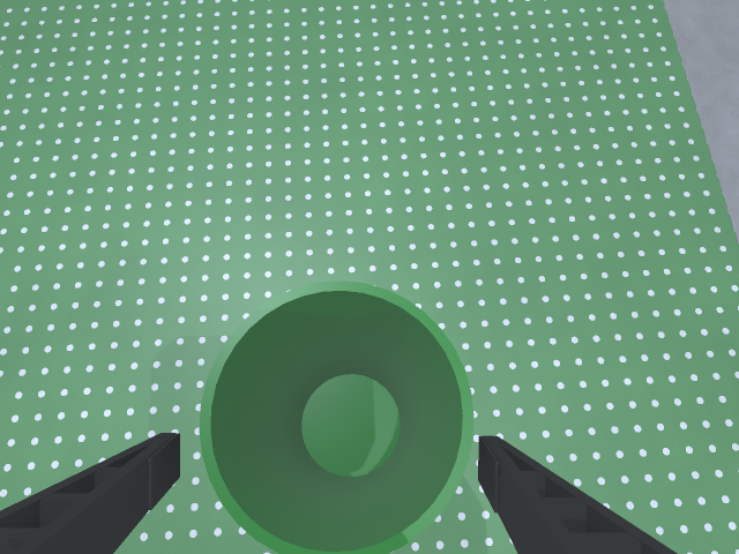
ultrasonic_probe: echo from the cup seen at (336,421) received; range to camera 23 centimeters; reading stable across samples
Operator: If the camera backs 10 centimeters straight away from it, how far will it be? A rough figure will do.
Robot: 33 centimeters
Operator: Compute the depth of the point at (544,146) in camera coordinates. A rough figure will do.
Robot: 28 centimeters
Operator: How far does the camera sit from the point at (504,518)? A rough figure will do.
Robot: 12 centimeters
